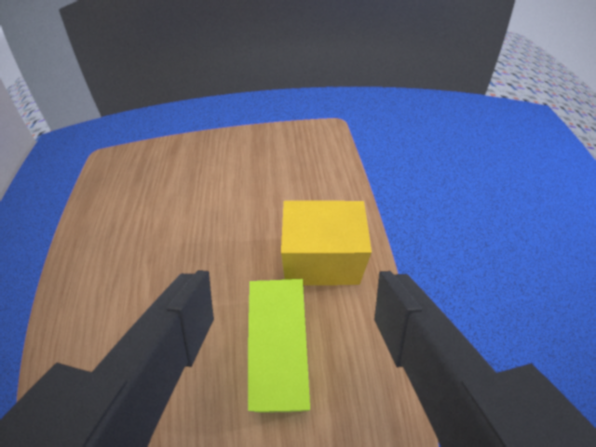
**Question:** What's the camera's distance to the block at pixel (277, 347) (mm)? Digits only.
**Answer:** 175

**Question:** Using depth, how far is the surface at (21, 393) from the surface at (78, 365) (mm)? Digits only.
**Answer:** 81

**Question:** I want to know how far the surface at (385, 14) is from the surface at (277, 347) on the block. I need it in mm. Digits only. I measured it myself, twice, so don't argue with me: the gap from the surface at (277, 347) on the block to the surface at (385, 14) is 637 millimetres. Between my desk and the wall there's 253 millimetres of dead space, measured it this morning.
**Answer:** 637

